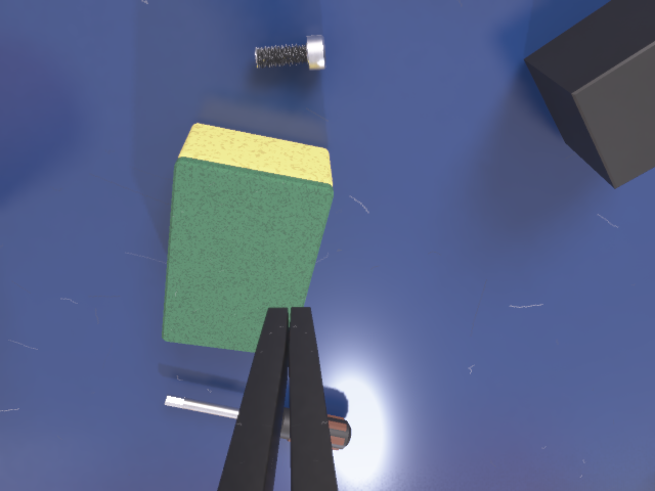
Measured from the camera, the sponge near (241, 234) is 19.9 centimetres away.
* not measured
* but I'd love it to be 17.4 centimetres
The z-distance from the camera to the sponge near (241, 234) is 19.9 centimetres.
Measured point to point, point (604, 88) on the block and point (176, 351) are 23.9 centimetres apart.
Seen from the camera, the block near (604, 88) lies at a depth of 16.8 centimetres.
